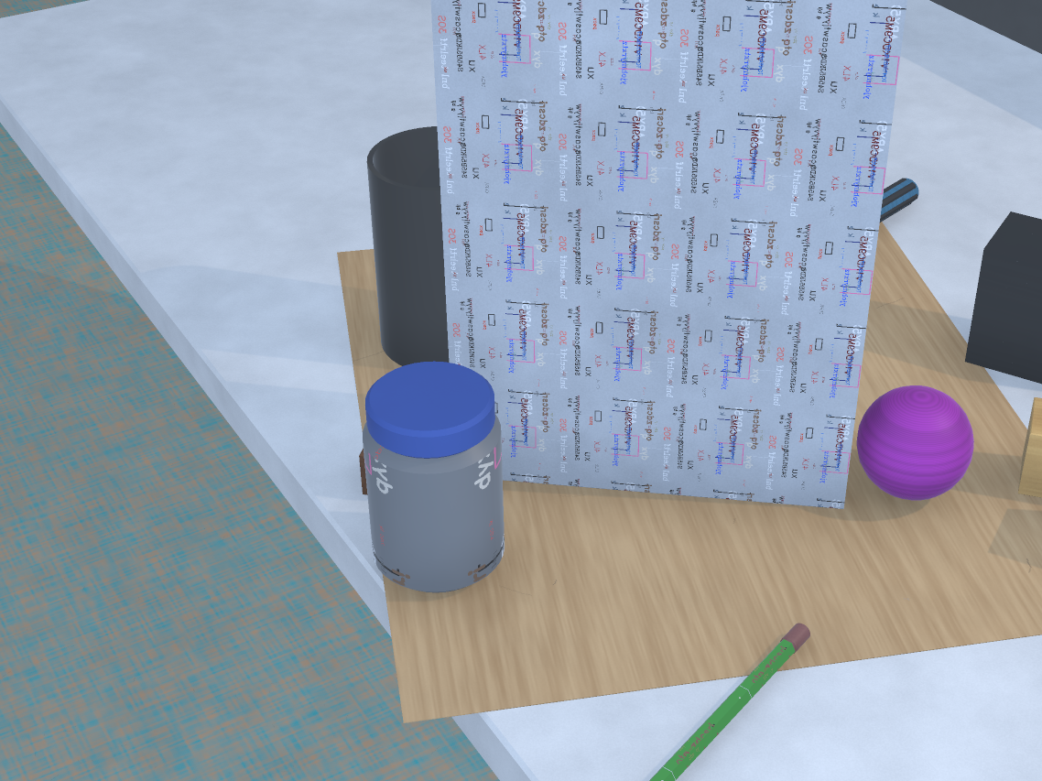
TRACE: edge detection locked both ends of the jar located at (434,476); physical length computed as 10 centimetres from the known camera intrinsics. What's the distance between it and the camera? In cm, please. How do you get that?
Real size: about 10.0 cm (as stated)
Opposite edges: (429, 361), (436, 591)
Apparent size = sqrt((436 - 429)^2 + (591 - 361)^2) = 230 px
Focal length: about 1630 px
Depth = focal length * real size / apparent size = 1630 * 10.0 / 230 = 70.9 cm
